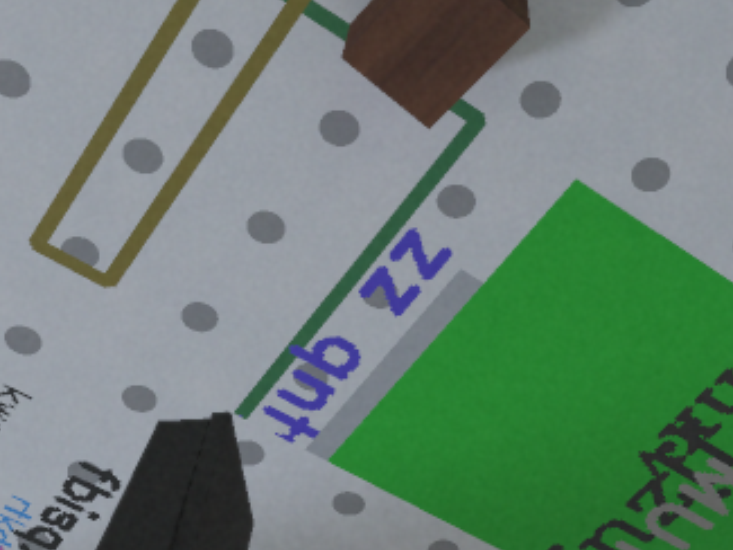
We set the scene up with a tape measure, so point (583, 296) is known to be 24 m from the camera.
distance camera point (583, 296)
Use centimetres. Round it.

Roughly 24 cm. The 24 m figure must have the wrong number or unit.

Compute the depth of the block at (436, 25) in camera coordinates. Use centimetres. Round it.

It's 19 cm away.

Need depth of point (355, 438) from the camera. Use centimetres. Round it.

It's 27 cm away.

